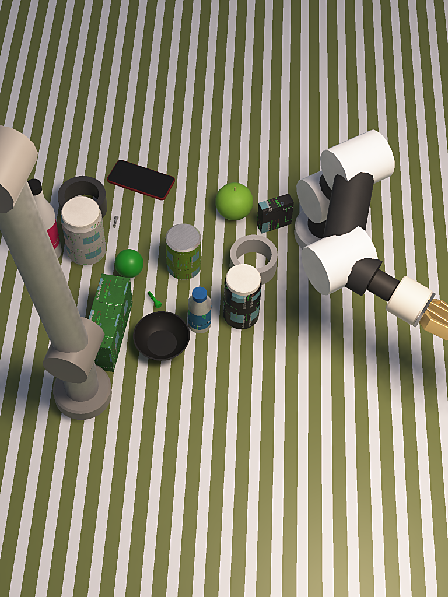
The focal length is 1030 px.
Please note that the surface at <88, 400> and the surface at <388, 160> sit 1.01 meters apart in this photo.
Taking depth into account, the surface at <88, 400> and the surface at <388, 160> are 1.01 meters apart.
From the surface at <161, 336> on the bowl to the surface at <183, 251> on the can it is 0.25 meters.
